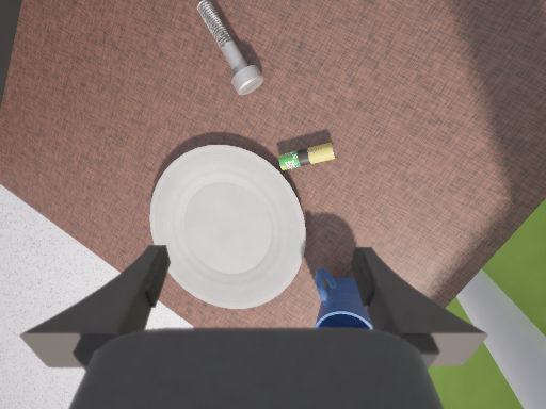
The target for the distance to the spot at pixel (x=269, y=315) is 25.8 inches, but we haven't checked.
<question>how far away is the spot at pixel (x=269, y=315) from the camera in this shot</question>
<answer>18.1 inches</answer>
